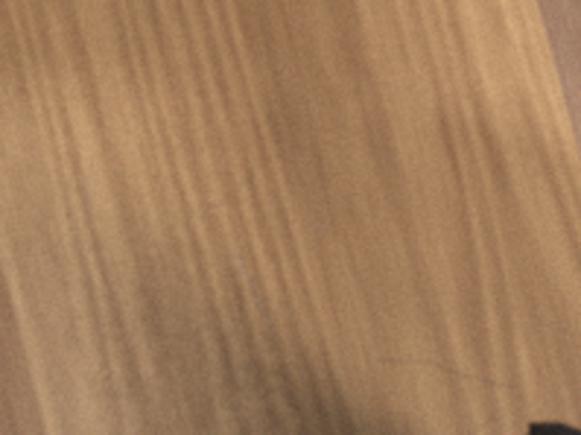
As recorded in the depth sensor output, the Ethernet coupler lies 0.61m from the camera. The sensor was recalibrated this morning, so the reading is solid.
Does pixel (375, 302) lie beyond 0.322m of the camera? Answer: Nope
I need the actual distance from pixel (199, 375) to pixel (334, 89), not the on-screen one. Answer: ~0.062m
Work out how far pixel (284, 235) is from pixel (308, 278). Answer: ~0.01m
